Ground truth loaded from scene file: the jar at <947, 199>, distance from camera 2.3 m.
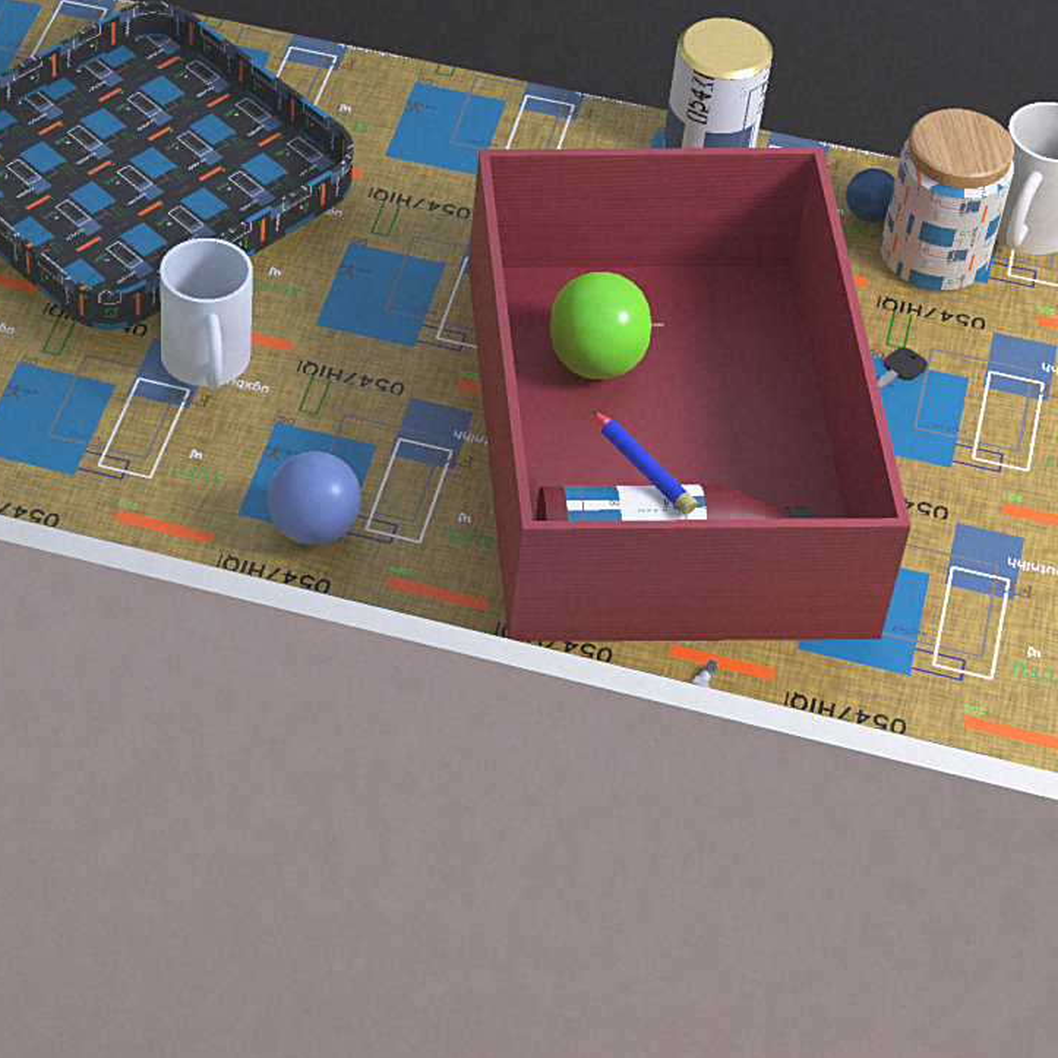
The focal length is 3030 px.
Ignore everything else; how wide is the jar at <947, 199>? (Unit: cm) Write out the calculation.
Distance ≈ 230.0 cm (as stated)
Edges: (894, 186), (1001, 212)
Span in pixels = sqrt((1001 - 894)^2 + (212 - 186)^2) = 110 px
True span = distance * span in pixels / focal length = 230.0 * 110 / 3030 = 8.3 cm
